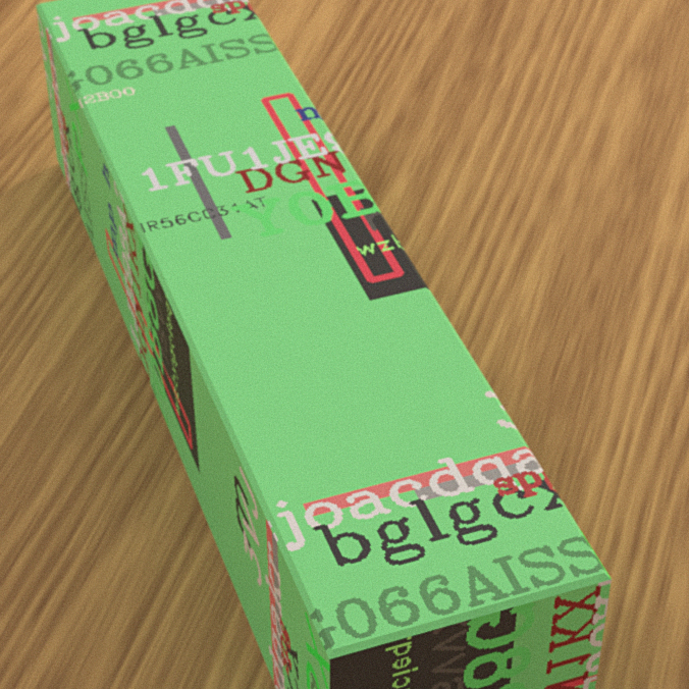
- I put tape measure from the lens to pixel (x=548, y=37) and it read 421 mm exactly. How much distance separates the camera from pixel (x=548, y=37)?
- That's given as 421 mm.
